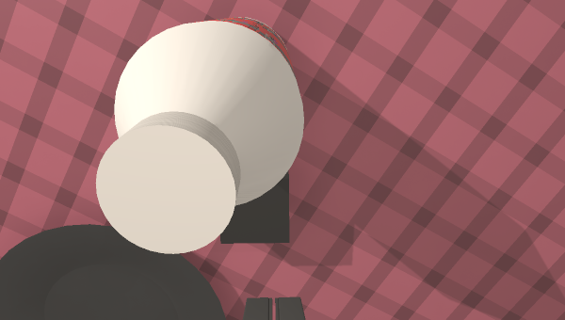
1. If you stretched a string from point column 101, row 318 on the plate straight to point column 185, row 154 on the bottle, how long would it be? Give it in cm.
32.1 cm
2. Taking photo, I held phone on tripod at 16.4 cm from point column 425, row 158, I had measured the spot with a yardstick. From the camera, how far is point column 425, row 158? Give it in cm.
16.4 cm
